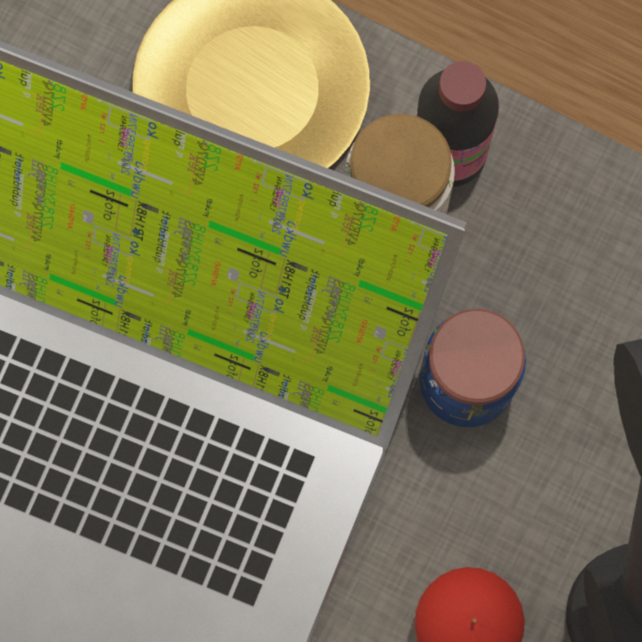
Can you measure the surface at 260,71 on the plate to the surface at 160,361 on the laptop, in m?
0.231
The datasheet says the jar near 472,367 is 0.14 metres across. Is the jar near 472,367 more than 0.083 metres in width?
Yes.
